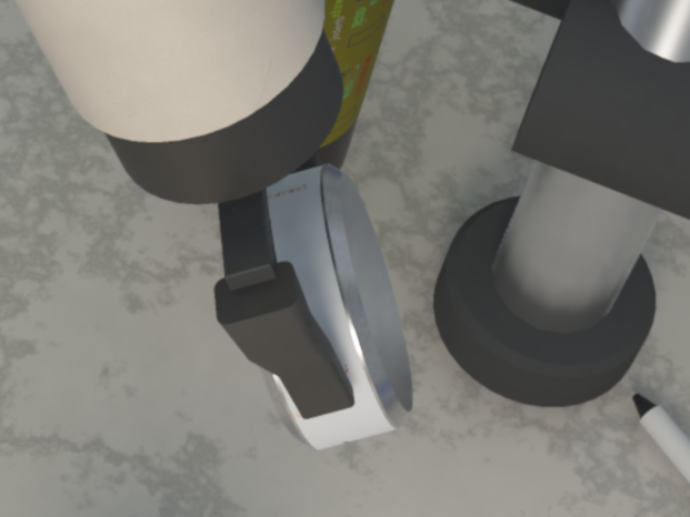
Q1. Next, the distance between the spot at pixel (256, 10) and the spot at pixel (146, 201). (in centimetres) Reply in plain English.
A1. About 47.3 centimeters.

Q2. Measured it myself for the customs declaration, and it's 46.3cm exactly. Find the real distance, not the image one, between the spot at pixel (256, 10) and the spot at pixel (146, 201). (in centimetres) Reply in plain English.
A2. It comes to 46.3 centimeters.

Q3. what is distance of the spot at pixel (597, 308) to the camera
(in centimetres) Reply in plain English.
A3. 93.9 centimeters.

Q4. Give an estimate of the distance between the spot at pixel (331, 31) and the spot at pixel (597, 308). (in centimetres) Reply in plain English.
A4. It comes to 16.8 centimeters.

